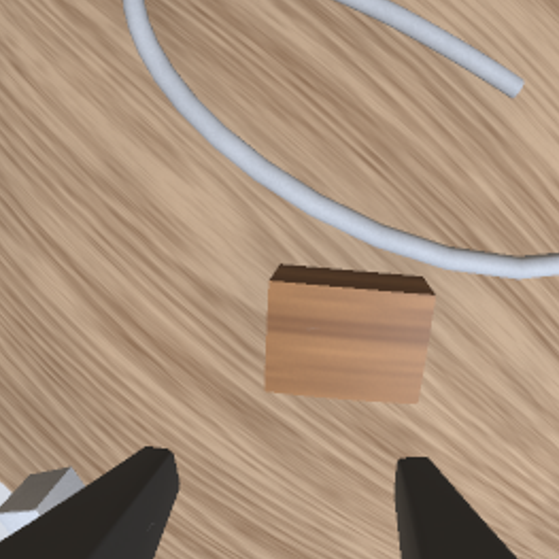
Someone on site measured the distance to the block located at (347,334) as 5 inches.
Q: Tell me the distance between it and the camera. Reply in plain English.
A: It's 5 inches.
